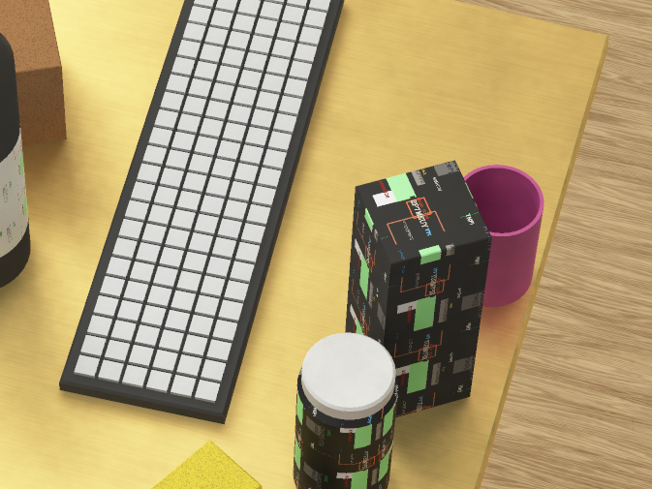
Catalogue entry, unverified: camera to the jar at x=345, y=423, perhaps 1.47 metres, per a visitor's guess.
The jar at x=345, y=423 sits 1.99 metres from the camera.
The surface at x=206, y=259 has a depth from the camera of 2.21 metres.
